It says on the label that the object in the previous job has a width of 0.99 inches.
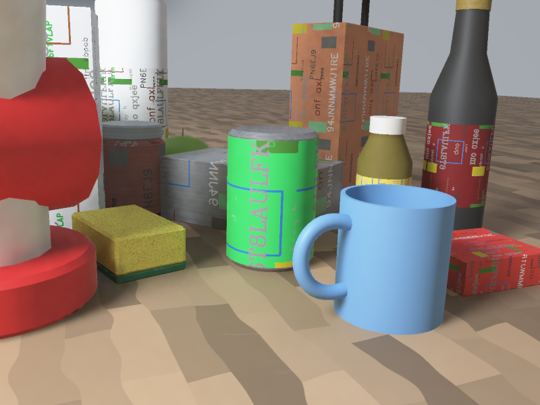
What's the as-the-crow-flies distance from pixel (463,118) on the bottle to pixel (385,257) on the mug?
8.5 inches

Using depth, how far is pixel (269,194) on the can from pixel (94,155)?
5.2 inches

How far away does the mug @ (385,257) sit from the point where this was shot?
12.9 inches

